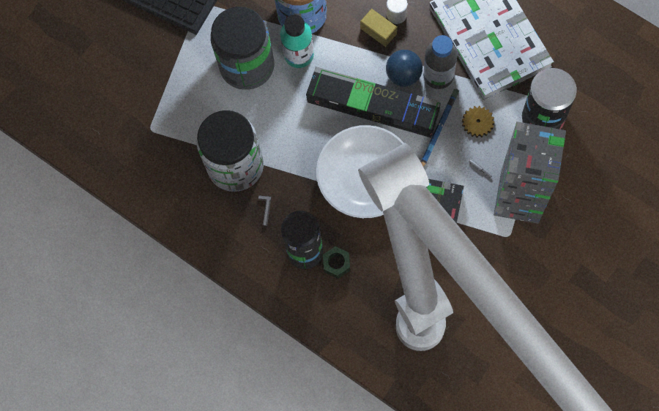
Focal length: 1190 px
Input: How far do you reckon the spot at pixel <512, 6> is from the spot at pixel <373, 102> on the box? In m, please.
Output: Around 0.28m.
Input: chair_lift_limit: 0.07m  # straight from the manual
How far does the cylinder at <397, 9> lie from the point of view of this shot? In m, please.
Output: Around 1.83m.
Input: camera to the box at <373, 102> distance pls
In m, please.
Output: Around 1.8m.
